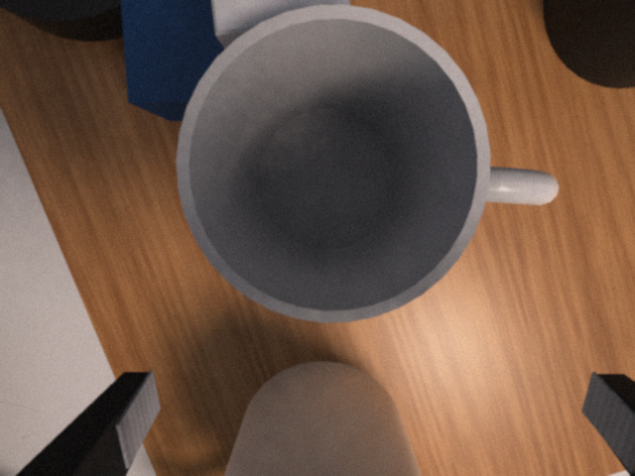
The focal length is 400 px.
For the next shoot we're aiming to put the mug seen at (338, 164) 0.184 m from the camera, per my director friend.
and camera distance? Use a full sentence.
The distance from the camera to the mug seen at (338, 164) is 0.193 m.
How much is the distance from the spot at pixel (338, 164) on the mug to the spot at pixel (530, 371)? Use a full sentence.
Measured in 3D, the distance from the spot at pixel (338, 164) on the mug to the spot at pixel (530, 371) is 0.147 m.
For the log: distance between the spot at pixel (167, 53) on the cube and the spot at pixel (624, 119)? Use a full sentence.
A string stretched from the spot at pixel (167, 53) on the cube to the spot at pixel (624, 119) would measure 0.209 m.
